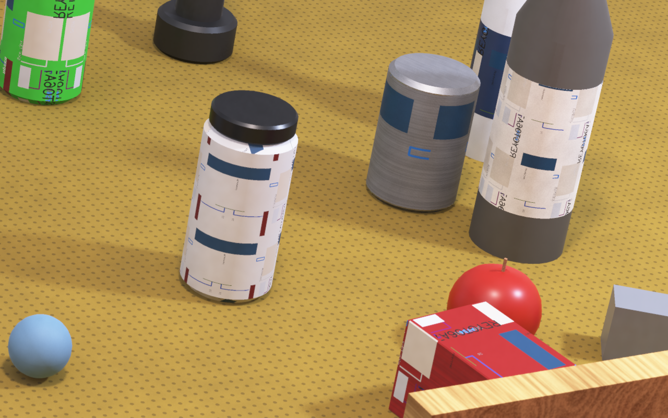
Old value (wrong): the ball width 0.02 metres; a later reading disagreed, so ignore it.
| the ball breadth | 0.04 metres |
